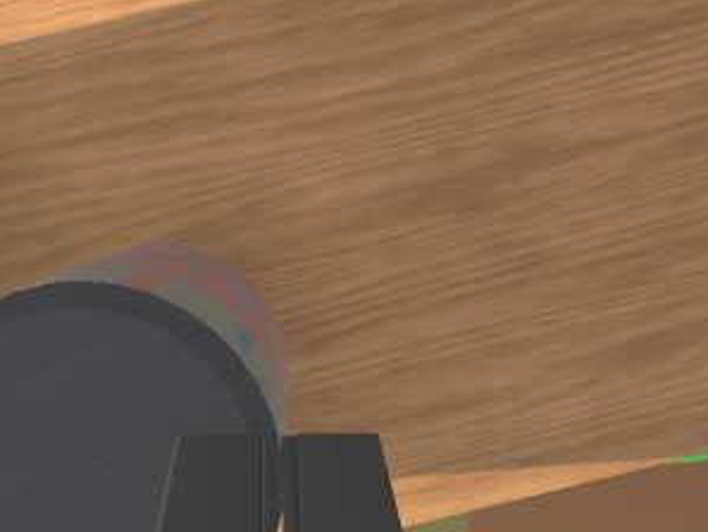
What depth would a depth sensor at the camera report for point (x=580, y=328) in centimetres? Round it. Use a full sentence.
The distance between the lens and point (x=580, y=328) is 32 cm.

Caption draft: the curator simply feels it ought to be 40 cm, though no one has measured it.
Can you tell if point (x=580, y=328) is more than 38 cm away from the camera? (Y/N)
N.

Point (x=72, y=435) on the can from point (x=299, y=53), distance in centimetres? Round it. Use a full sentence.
The straight-line distance between point (x=72, y=435) on the can and point (x=299, y=53) is 15 cm.

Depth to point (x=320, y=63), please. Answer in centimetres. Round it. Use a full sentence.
The range from the camera to point (x=320, y=63) is 31 cm.

